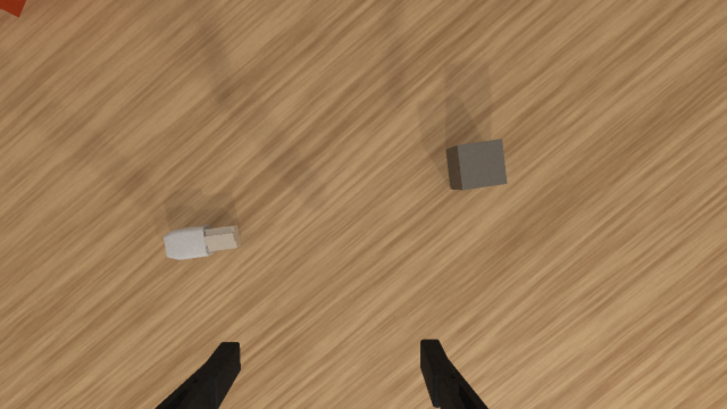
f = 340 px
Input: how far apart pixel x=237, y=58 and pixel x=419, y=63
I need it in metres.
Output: Looks like 0.1 metres.
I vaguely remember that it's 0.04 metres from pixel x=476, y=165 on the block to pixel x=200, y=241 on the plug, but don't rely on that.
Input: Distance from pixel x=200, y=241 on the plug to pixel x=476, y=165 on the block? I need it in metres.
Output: Around 0.14 metres.
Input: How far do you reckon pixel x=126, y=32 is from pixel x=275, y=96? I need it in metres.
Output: They're about 0.08 metres apart.
